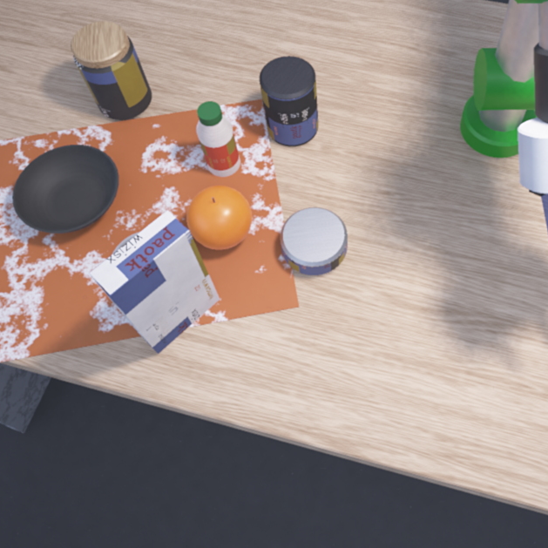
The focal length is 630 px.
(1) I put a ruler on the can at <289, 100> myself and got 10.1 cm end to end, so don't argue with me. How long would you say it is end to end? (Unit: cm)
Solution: 10.1 centimeters
